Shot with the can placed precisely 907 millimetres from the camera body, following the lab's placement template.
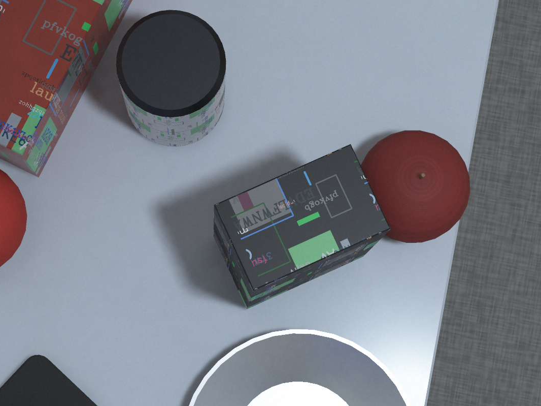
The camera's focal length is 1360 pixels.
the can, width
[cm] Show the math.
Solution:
Depth ≈ 90.7 cm (as stated)
Endpoints: (117, 77), (225, 77)
Apparent span = 225 - 117 = 108 px
Real span = depth × apparent span / focal length = 90.7 × 108 / 1360 = 7.2 cm
